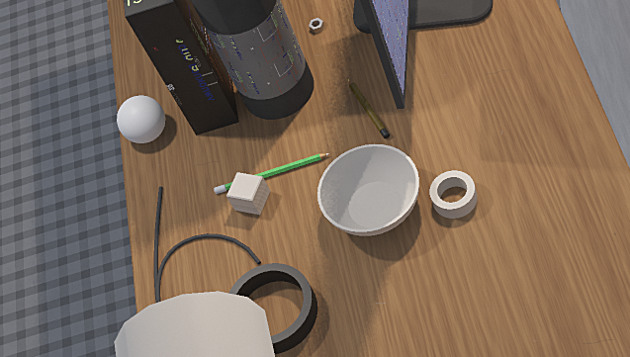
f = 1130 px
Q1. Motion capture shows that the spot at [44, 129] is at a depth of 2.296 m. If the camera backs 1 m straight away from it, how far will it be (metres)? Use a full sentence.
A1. Going by the figure you gave, it's 3.296 m.

